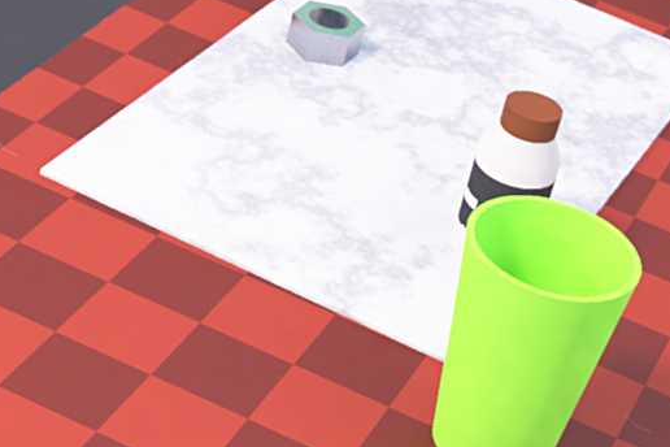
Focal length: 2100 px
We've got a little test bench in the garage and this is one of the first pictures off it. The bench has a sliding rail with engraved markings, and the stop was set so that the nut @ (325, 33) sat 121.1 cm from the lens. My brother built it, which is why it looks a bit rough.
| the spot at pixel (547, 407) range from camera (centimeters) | 91.6 |
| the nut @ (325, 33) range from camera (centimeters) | 121.1 |
